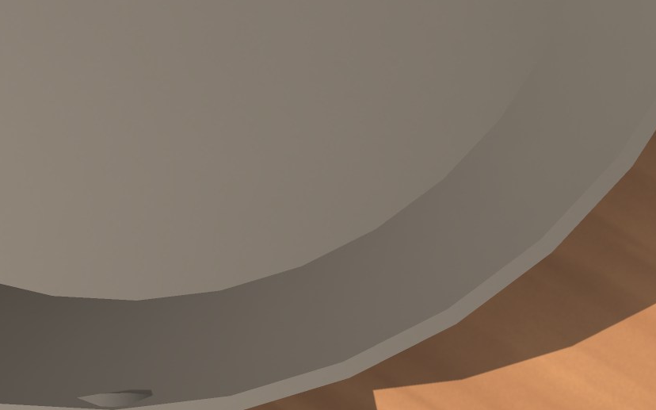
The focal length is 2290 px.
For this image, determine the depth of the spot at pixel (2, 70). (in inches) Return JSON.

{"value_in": 17.7}

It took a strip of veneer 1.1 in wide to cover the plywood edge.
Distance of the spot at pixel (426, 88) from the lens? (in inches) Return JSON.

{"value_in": 17.6}

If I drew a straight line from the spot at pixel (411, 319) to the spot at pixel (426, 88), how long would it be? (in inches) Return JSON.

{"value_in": 2.5}

